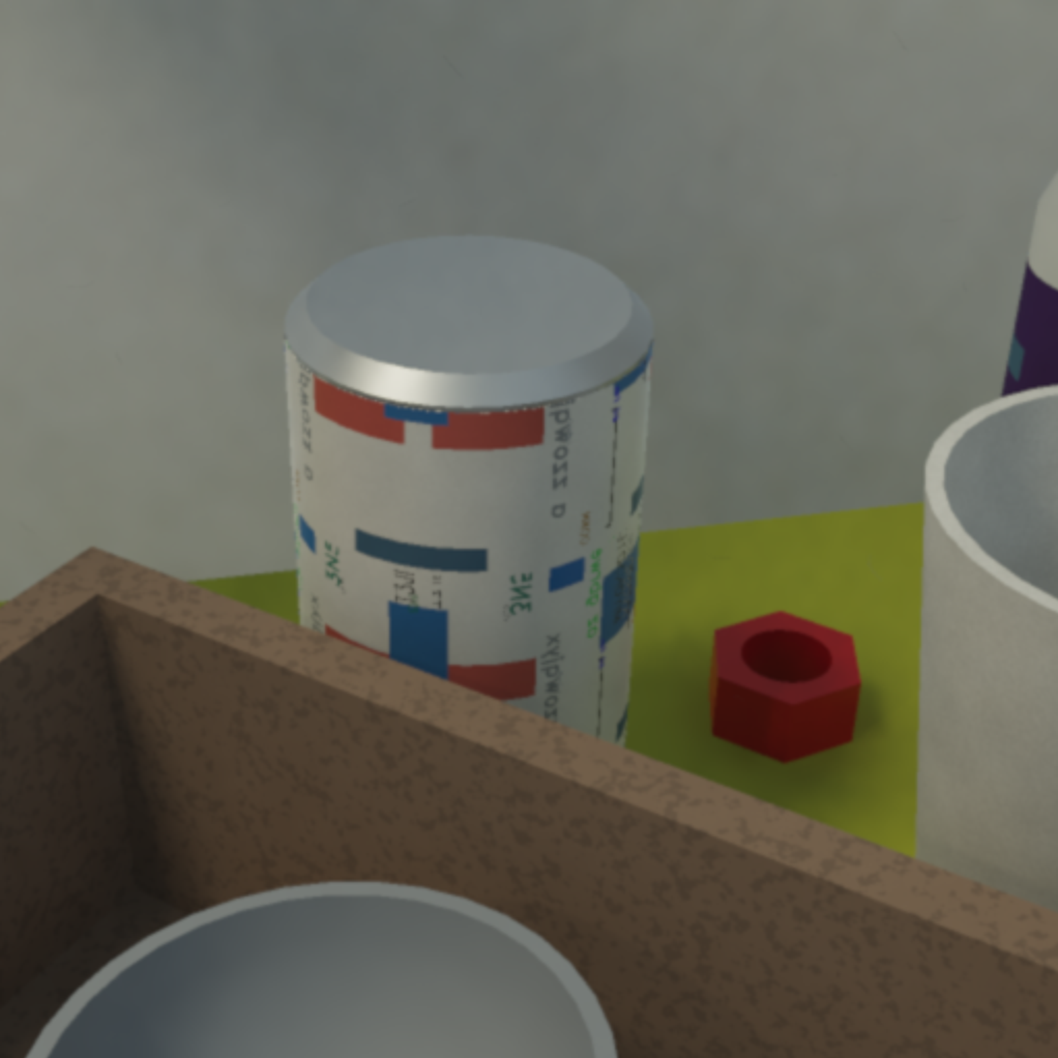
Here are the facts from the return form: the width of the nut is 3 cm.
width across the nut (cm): 3
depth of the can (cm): 28
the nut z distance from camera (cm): 37
